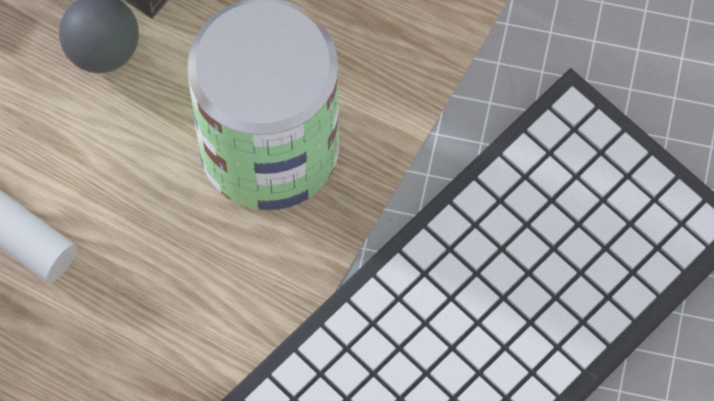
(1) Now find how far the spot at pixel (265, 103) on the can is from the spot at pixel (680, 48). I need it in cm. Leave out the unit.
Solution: 26
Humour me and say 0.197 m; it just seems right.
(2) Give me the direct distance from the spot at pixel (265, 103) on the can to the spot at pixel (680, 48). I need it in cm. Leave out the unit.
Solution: 26
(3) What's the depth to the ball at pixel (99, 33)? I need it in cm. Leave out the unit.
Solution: 125.9
